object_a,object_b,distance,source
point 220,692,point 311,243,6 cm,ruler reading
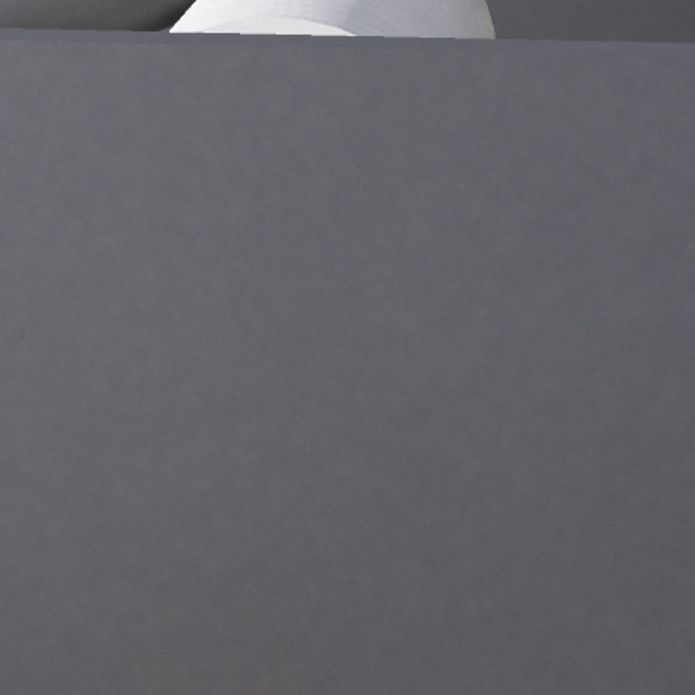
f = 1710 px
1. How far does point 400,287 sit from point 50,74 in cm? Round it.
Around 4 cm
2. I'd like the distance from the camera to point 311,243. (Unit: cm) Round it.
Around 18 cm
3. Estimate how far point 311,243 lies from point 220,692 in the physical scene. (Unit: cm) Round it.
6 cm
